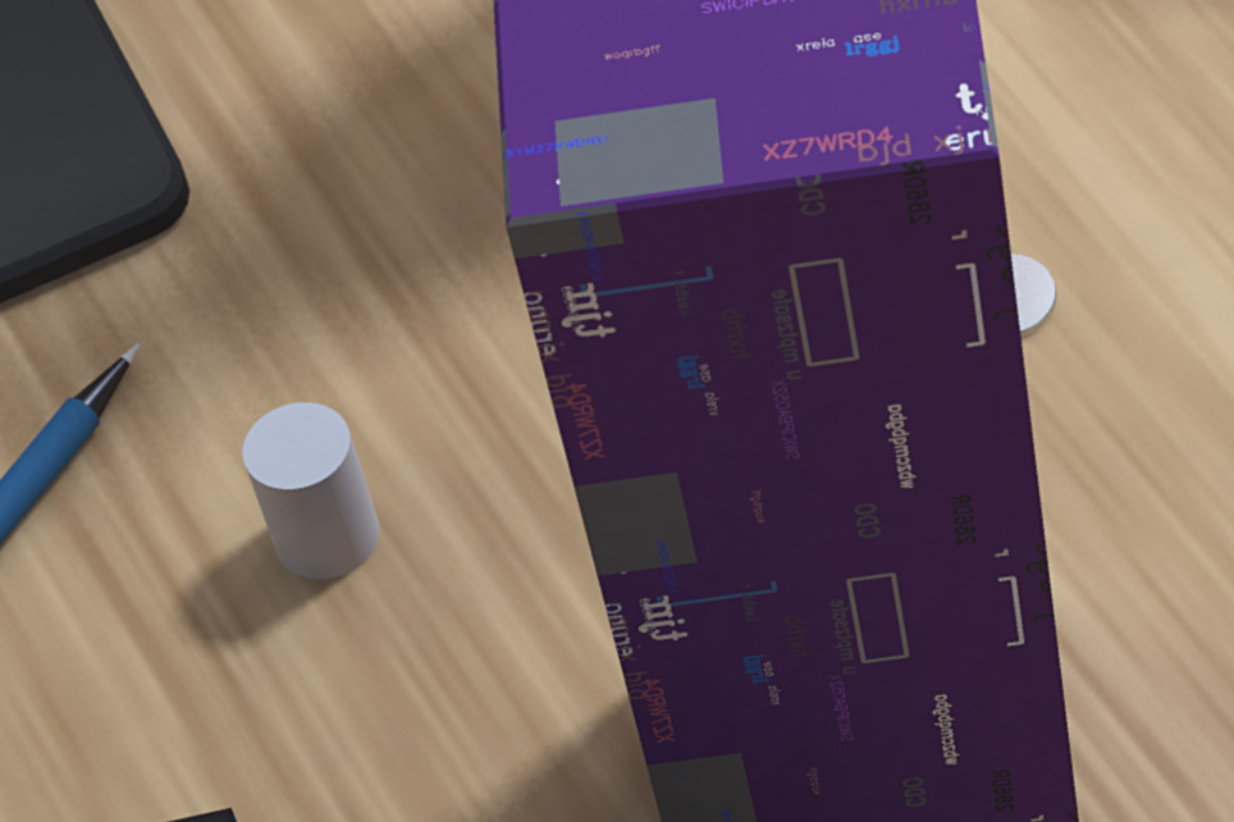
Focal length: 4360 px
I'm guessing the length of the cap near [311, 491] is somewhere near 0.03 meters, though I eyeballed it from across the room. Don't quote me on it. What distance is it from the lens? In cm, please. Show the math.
True size ≈ 3.2 cm
Edges: (283, 406), (339, 575)
Apparent size = sqrt((339 - 283)^2 + (575 - 406)^2) = 178 px
Depth = focal length * true size / apparent size = 4360 * 3.2 / 178 = 78.4 cm
